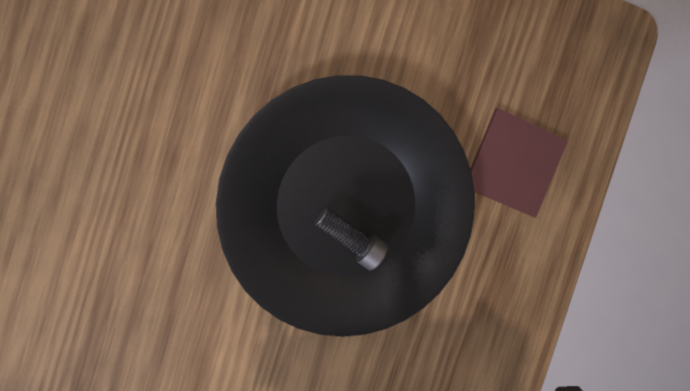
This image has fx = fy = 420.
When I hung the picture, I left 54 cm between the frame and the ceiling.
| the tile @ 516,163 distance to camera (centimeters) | 27 |
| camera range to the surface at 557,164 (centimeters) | 27 |
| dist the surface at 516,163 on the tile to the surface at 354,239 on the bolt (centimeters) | 12 |
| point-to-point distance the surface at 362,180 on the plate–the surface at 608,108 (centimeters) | 17 |
